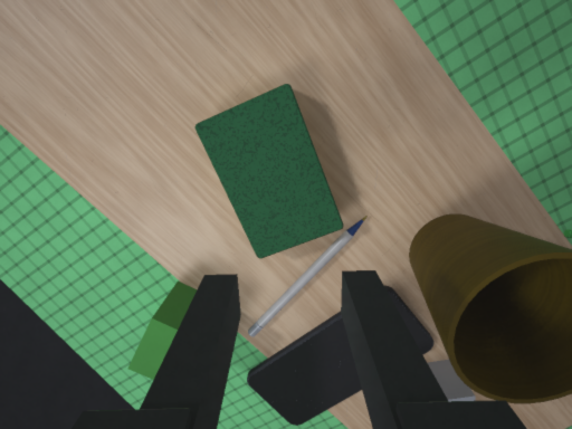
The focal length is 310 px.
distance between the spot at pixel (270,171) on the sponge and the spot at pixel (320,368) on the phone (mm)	183
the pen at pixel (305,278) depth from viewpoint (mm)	251
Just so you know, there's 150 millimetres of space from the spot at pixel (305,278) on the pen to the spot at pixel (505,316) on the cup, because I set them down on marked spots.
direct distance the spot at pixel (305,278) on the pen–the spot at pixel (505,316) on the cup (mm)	150
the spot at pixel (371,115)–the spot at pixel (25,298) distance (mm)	351
